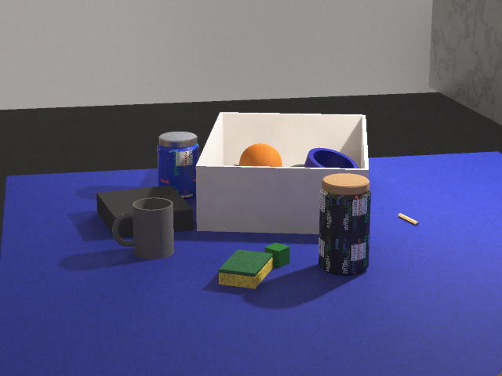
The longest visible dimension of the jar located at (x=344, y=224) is 0.16 meters.
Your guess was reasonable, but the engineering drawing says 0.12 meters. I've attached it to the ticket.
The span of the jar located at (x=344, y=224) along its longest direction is 0.12 meters.
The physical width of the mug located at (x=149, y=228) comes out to 0.07 meters.
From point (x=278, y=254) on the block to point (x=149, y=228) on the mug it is 0.16 meters.
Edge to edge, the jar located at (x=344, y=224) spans 0.06 meters.
